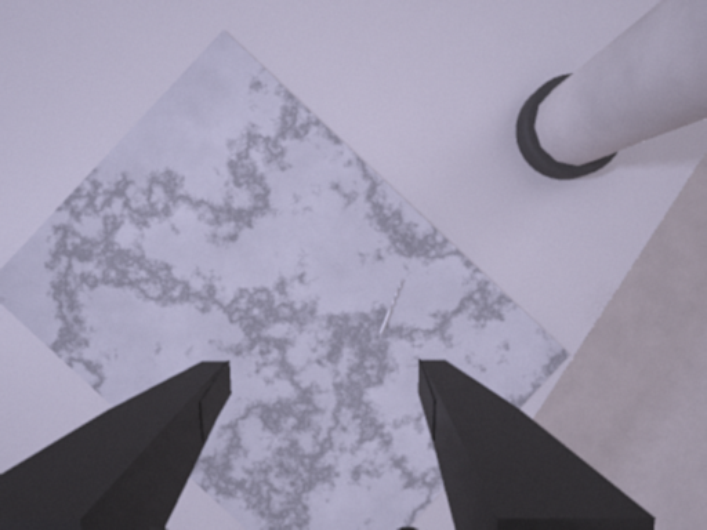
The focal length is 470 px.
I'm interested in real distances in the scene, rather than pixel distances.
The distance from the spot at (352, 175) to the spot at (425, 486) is 0.29 meters.
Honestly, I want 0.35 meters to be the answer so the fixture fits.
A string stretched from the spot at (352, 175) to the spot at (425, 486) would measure 0.29 meters.
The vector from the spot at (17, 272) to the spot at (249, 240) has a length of 0.21 meters.
